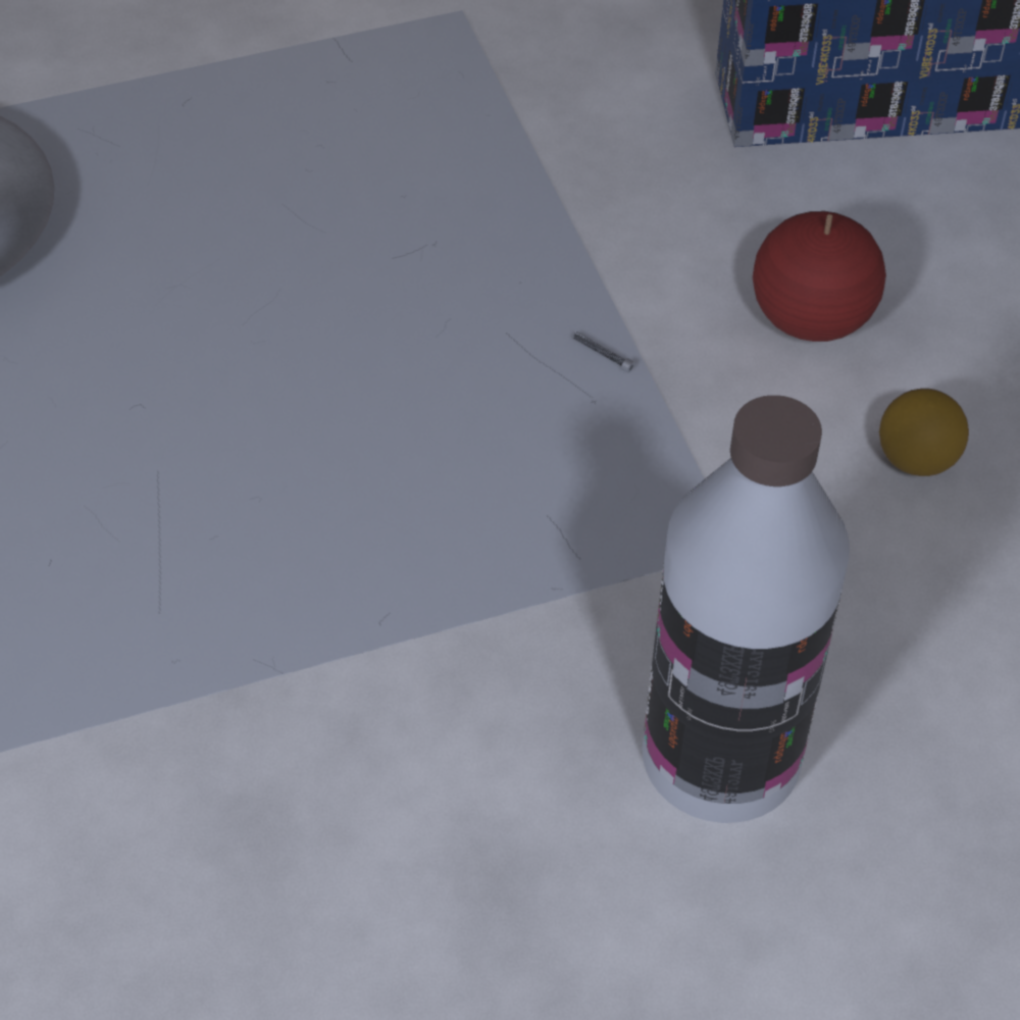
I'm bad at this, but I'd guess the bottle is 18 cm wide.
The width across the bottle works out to 6.4 cm.
